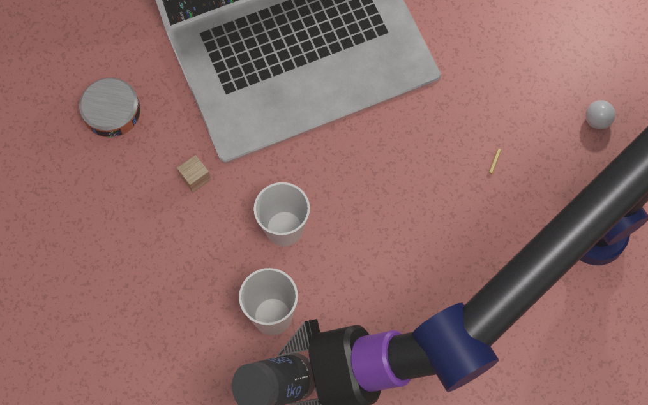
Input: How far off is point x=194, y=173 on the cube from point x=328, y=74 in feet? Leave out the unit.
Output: 0.8
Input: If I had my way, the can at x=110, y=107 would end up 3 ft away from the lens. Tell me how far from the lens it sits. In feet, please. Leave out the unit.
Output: 5.5
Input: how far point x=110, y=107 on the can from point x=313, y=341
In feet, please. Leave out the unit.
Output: 1.9
